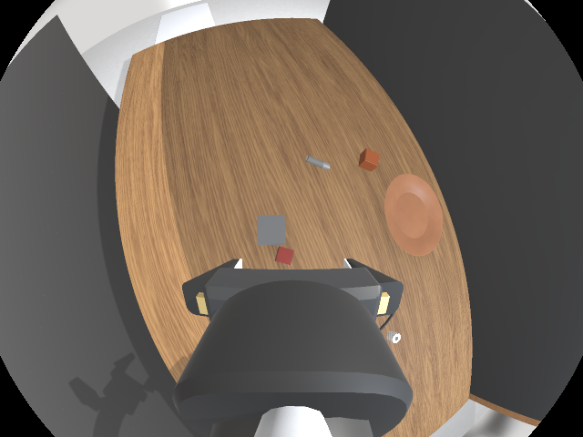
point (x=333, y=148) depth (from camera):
41.8cm.
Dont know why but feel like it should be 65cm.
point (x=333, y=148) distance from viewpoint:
41.8cm.
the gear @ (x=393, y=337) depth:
33.3cm.
